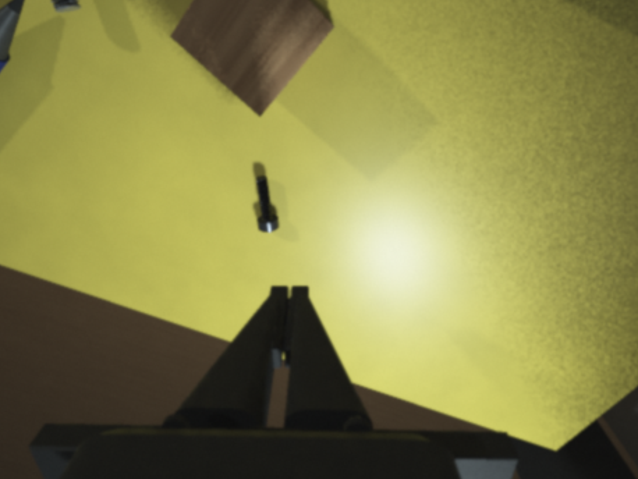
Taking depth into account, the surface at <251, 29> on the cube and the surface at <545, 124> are 13.5 centimetres apart.
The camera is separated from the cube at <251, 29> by 12 centimetres.
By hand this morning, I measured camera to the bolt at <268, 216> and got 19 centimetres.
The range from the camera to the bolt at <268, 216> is 19 centimetres.
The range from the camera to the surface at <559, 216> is 19.4 centimetres.
